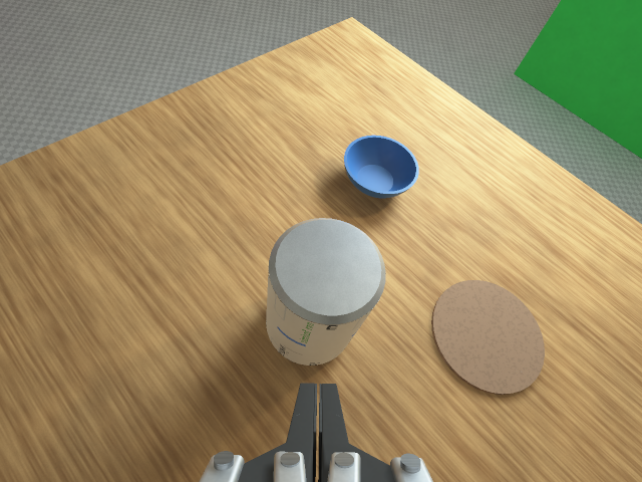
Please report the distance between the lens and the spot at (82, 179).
Looks like 37.2 cm.
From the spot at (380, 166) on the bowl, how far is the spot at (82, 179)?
My estimate is 30.3 cm.
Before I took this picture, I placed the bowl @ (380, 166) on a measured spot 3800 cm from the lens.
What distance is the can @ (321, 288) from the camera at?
22.8 cm from the camera.
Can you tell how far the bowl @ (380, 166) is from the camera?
Roughly 42.9 cm. The 3800 cm figure must have the wrong number or unit.
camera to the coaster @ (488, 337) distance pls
Estimated at 34.2 cm.
